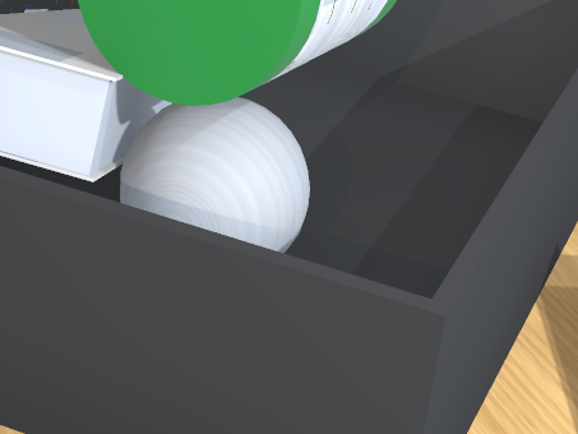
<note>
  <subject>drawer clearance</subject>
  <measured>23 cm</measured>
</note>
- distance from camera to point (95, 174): 46.4 cm
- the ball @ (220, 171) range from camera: 46.2 cm
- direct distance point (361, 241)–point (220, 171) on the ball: 8.1 cm
